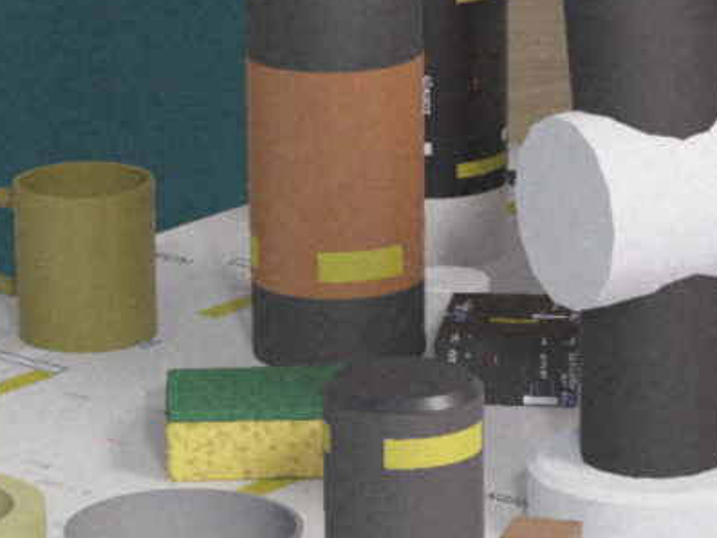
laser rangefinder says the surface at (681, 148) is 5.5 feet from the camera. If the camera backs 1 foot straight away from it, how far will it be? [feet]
6.5 feet.
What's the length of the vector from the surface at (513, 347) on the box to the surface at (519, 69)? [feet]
9.5 feet.
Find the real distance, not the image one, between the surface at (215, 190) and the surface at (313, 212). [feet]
4.7 feet.
